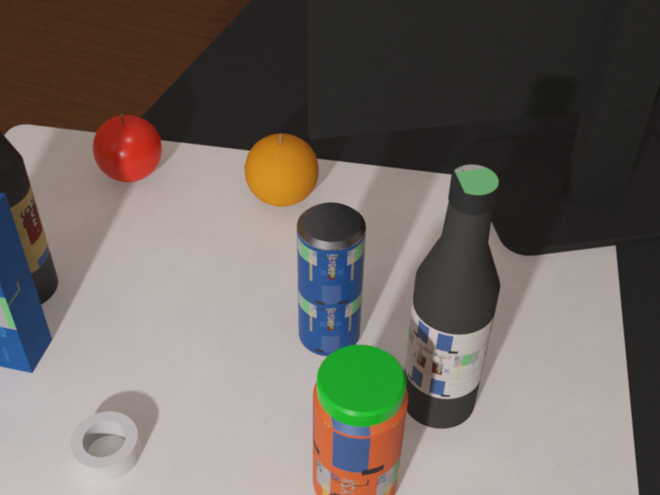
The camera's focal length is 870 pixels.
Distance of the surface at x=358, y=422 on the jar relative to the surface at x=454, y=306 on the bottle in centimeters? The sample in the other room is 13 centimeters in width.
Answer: 10.6 centimeters
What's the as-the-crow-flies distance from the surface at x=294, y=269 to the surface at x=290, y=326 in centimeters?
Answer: 7 centimeters
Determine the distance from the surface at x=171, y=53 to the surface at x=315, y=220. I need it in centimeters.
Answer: 166.5 centimeters
